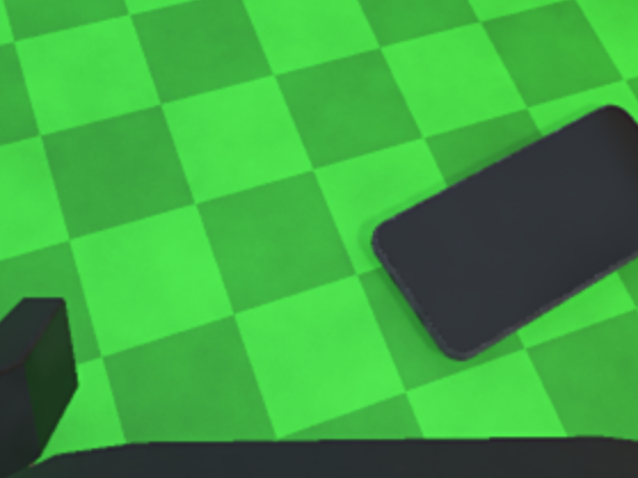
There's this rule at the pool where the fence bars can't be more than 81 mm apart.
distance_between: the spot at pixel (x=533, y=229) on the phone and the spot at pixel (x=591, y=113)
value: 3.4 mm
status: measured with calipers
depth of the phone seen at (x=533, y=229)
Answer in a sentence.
I'd estimate 405 mm.
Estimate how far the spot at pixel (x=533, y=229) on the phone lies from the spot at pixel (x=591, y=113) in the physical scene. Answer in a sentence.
3.4 mm can't be right. It looks like about 75 mm.
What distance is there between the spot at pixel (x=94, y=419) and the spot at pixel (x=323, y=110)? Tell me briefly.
Somewhere around 179 mm.
